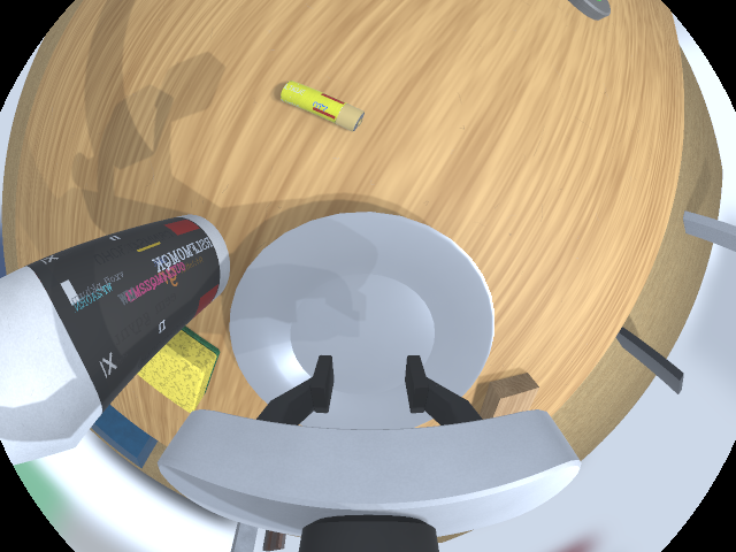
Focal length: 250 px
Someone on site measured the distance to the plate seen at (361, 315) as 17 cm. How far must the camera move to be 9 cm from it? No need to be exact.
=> 8 cm
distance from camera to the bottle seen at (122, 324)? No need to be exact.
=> 6 cm
